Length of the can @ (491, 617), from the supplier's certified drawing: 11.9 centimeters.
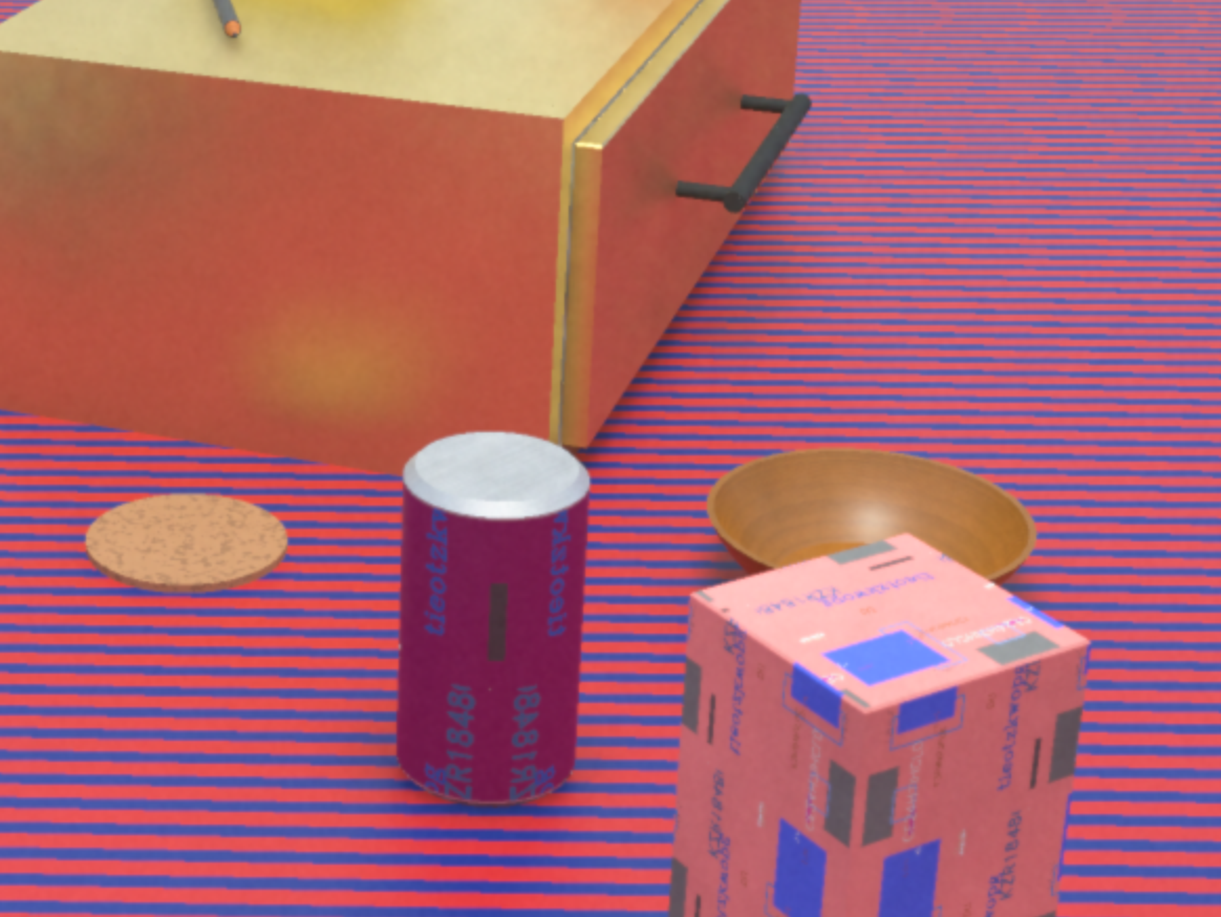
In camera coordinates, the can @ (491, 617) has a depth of 86.5 centimeters.
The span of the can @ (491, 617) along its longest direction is 11.9 centimeters.
